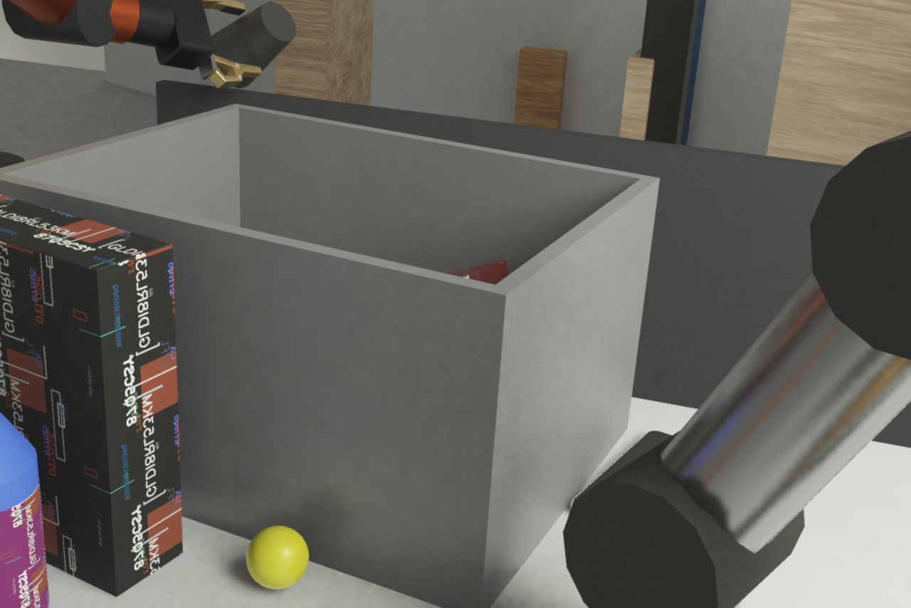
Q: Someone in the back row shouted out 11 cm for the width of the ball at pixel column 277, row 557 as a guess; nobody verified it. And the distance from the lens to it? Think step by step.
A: Actual size ≈ 3.9 cm
Endpoints: (246, 557), (308, 557)
Apparent size = 308 − 246 = 62 px
Focal length ≈ 1150 px
Distance from the camera = focal length × actual size ÷ apparent size = 1150 × 3.9 ÷ 62 = 72.3 cm
